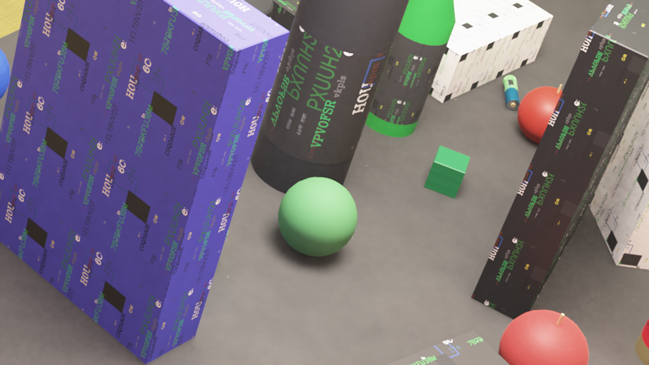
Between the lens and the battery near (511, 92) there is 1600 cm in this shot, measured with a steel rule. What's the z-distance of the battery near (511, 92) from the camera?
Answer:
Roughly 1563 mm. The 1600 cm figure must have the wrong number or unit.
